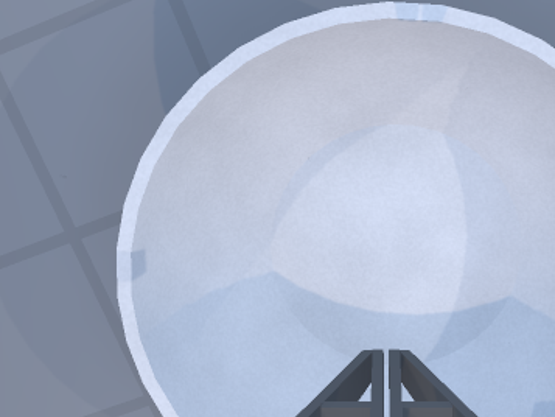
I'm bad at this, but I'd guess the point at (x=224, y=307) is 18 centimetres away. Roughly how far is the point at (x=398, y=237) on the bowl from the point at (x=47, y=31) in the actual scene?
10 centimetres

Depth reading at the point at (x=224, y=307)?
20 centimetres

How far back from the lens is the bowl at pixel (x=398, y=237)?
20 centimetres

